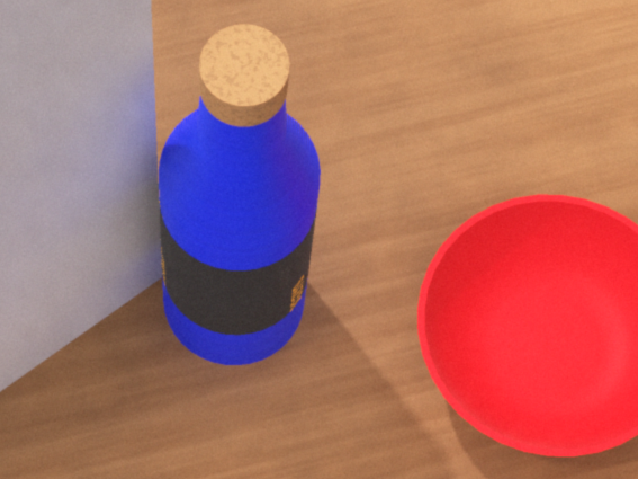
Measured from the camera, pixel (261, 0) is 103.4 cm away.
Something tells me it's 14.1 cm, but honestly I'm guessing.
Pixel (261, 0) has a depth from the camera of 103.4 cm.
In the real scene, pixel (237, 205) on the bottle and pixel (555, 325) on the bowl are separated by 20.8 cm, point to point.
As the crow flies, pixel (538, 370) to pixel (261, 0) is 20.9 cm.
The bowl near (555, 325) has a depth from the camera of 98.1 cm.
